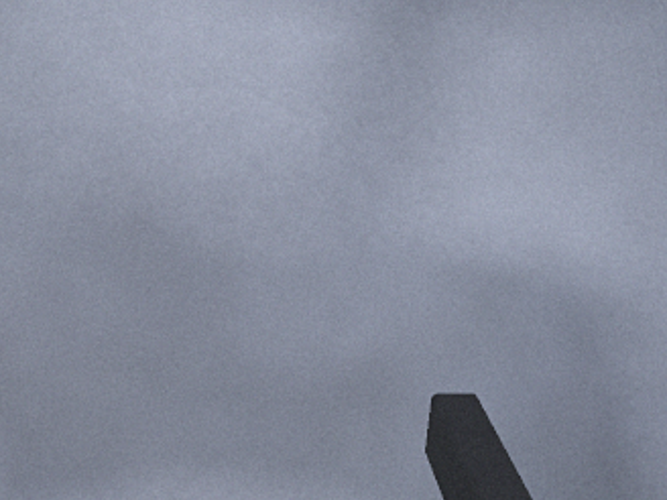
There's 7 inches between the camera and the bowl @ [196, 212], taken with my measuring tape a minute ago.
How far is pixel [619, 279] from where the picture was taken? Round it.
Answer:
7 inches.
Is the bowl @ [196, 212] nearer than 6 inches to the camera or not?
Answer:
No.
